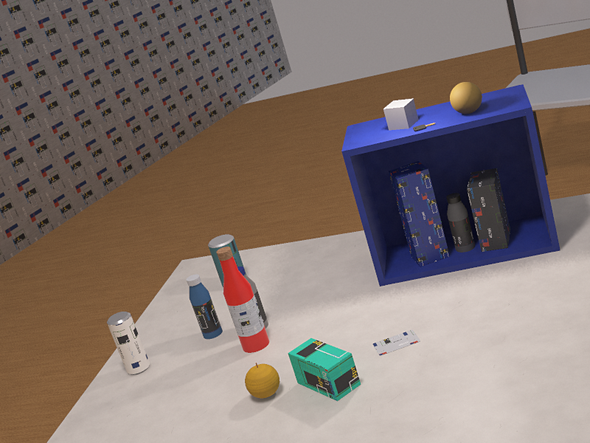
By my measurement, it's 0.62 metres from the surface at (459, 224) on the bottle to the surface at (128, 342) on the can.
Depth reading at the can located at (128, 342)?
About 1.62 metres

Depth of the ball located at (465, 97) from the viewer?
About 1.56 metres

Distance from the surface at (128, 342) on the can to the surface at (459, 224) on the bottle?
0.62 metres

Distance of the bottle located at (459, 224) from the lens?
About 1.68 metres

